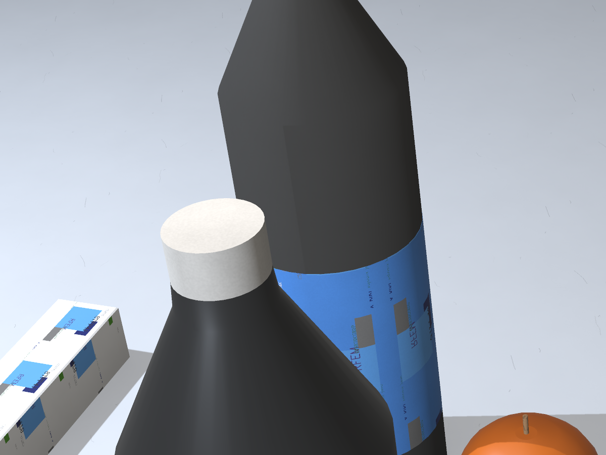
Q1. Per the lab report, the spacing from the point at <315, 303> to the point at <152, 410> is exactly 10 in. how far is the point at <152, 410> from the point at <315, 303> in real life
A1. 10 in

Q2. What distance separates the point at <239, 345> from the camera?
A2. 16 in

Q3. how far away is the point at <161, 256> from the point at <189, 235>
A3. 23.1 in

